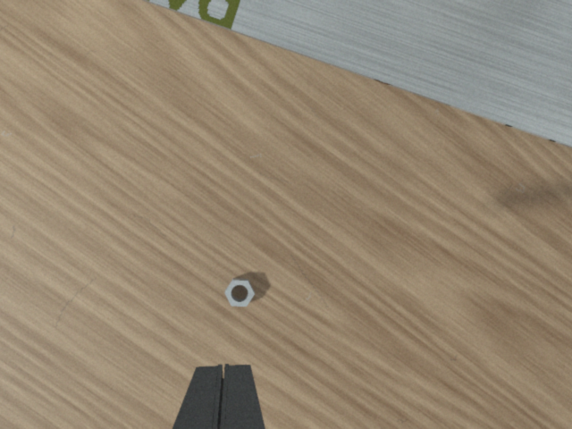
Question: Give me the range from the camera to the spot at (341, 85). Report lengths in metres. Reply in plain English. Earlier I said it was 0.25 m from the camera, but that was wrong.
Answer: The distance from the camera to the spot at (341, 85) is 0.24 m.

